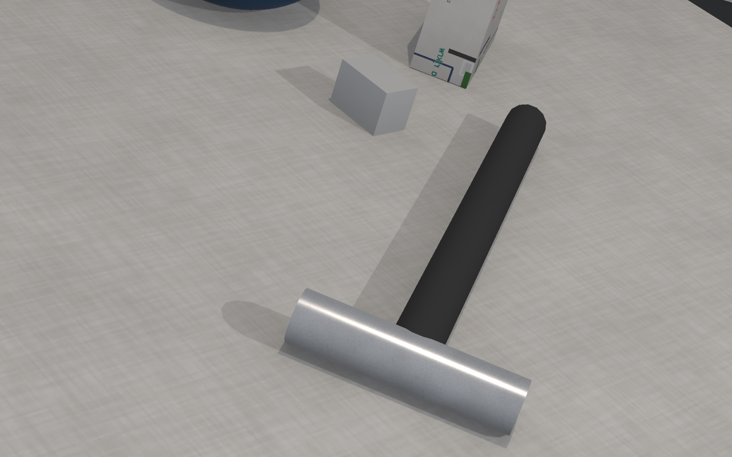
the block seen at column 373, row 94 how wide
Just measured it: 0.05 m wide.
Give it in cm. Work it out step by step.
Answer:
Real size = 5.0 cm (as stated)
So the width is 5.0 cm.
